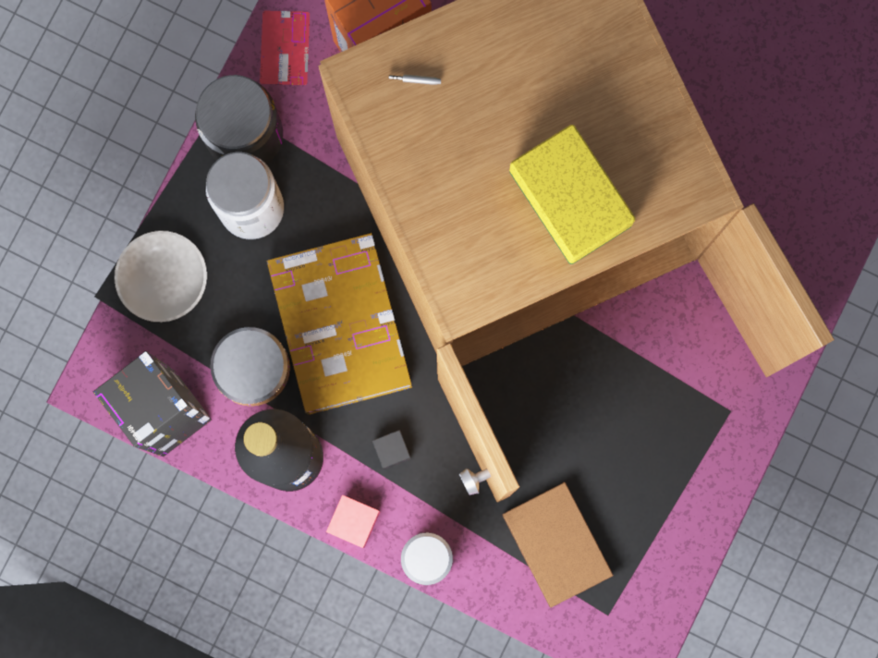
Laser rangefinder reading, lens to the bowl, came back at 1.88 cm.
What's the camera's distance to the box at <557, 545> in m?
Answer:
The camera is 1.83 meters from the box at <557, 545>.
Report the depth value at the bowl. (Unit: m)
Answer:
1.88 cm can't be right. It looks like about 1.88 meters.
